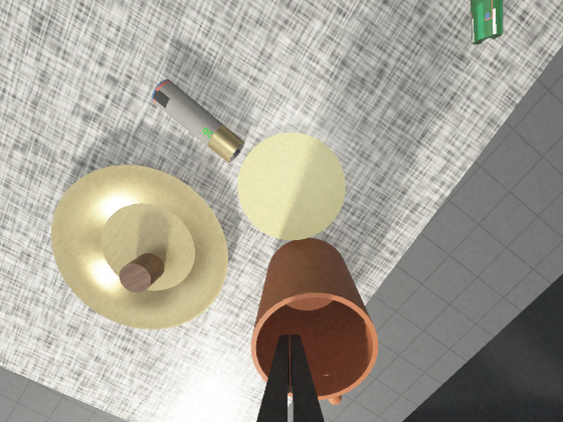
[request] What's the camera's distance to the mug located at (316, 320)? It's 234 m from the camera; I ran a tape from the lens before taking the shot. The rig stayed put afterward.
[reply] It looks closer to 234 millimetres, so I'd double-check that 234 m.
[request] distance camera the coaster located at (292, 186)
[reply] 226 millimetres
